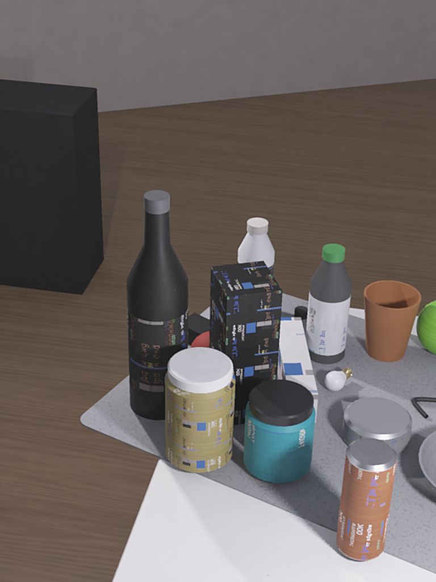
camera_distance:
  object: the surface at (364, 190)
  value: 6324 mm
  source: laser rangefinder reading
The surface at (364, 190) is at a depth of 6324 mm.
